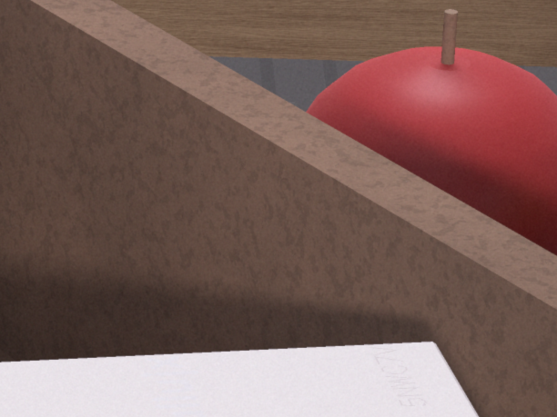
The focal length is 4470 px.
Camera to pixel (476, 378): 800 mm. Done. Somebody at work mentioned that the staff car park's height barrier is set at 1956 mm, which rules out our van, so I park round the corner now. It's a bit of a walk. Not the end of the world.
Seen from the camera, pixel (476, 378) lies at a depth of 800 mm.
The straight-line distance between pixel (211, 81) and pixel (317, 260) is 51 mm.
